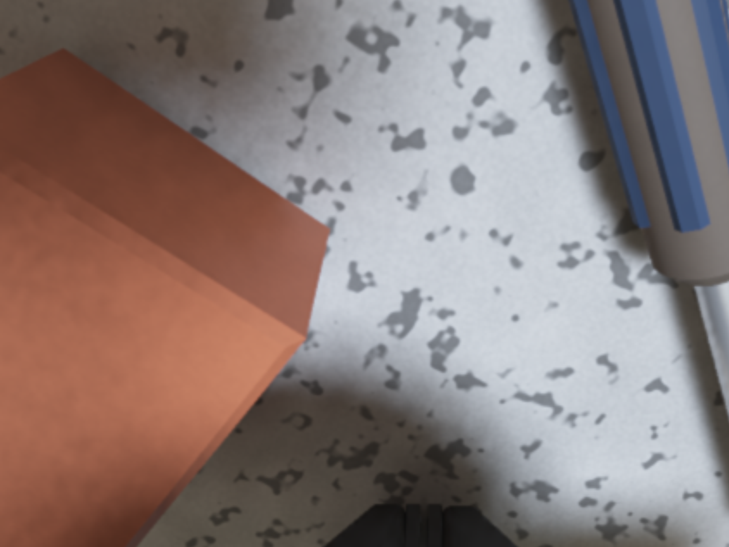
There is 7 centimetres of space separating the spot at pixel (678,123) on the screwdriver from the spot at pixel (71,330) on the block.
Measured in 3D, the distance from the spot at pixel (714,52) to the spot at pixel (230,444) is 9 centimetres.
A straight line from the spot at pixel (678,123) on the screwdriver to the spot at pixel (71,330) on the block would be 7 centimetres long.
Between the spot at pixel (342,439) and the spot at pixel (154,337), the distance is 5 centimetres.
